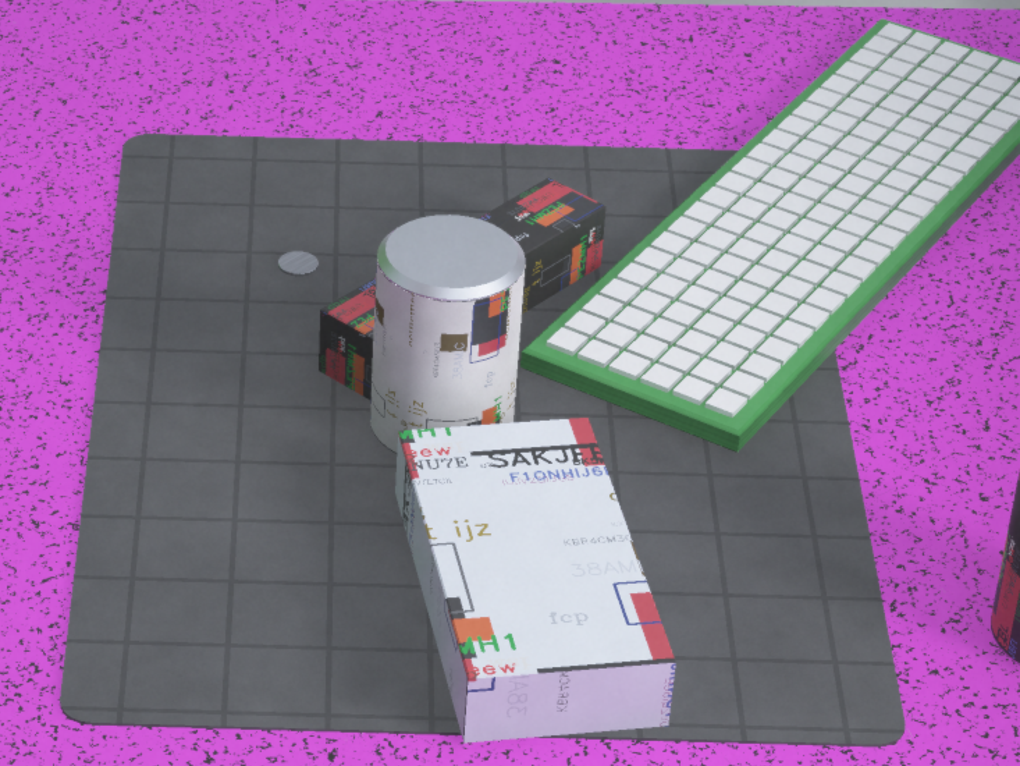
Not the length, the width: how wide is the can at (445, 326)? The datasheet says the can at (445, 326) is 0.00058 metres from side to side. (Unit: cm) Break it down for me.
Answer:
0.00058 metres can't be right, so I'll go by the picture.
Distance ~ 166.3 cm
Endpoints: (375, 332), (518, 338)
Span in pixels = sqrt((518 - 375)**2 + (338 - 332)**2) = 143 px
Focal length ~ 3320 px
Actual span = distance * span in pixels / focal length = 166.3 * 143 / 3320 = 7.2 cm
